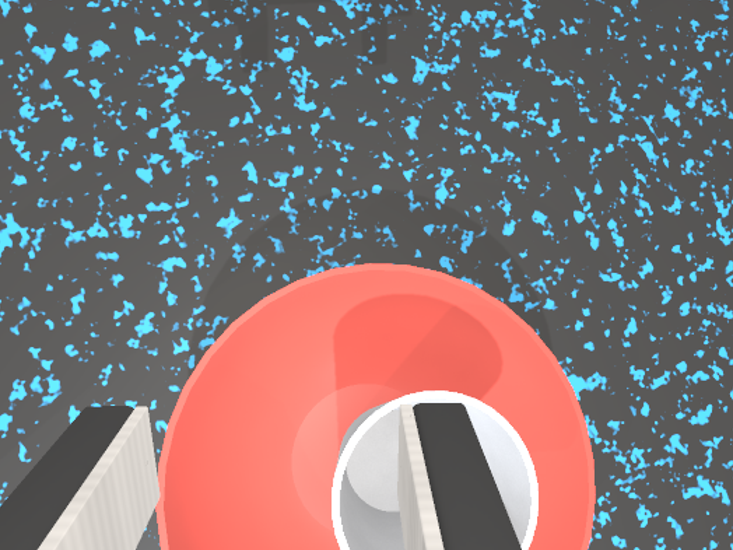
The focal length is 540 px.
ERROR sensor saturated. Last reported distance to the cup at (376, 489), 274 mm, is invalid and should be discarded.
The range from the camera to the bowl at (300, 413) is 281 mm.
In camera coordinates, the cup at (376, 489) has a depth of 276 mm.
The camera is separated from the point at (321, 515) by 276 mm.
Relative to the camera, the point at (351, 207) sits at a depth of 306 mm.
